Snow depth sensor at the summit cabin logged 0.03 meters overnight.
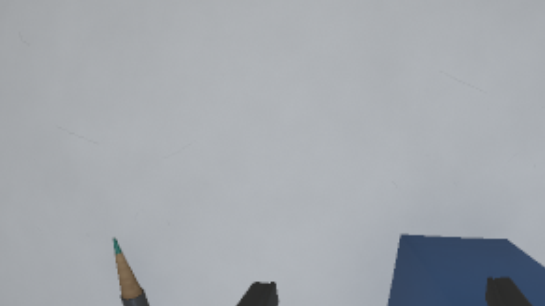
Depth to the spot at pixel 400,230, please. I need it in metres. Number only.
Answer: 0.193
